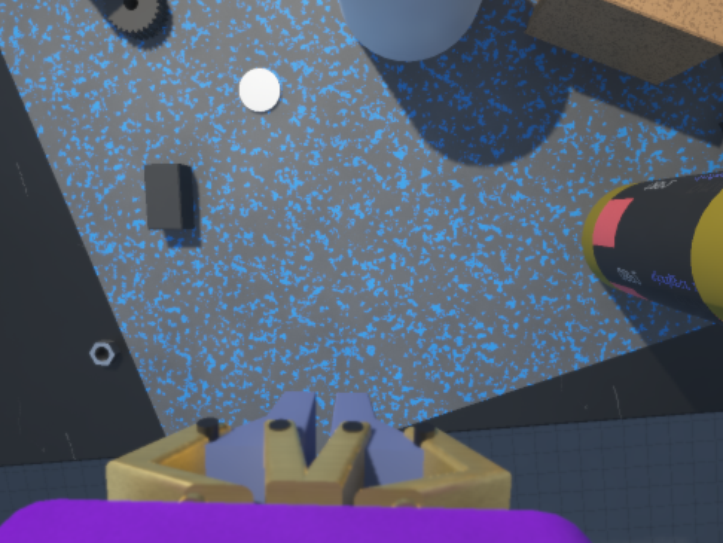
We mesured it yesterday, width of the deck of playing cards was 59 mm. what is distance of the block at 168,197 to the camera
Its depth is about 259 mm.
